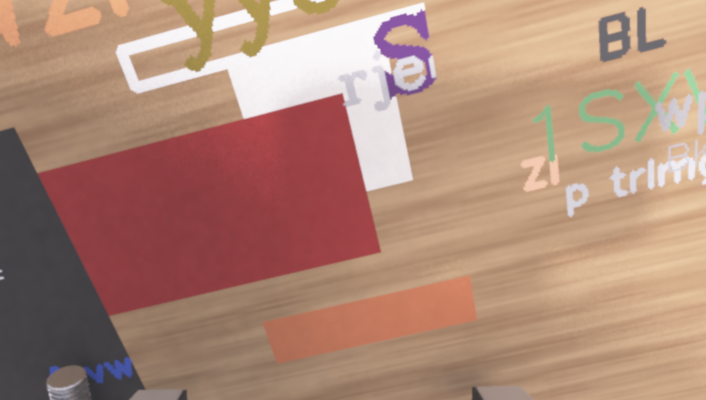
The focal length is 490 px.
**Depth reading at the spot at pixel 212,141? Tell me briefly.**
Looks like 9.3 cm.

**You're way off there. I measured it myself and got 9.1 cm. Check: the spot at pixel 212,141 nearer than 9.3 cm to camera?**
yes

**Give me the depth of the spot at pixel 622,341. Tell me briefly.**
11.3 cm.

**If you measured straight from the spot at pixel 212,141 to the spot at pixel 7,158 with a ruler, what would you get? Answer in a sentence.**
It comes to 3.9 cm.

